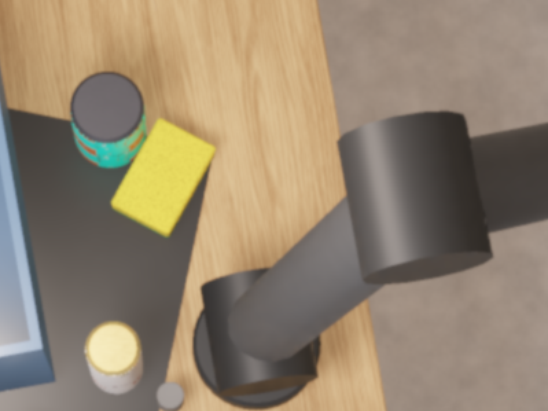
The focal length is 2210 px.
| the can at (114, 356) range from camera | 2.1m |
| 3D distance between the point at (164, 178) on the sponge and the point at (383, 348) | 0.83m |
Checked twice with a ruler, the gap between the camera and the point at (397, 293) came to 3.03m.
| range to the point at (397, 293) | 3.03m |
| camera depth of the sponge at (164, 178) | 2.26m |
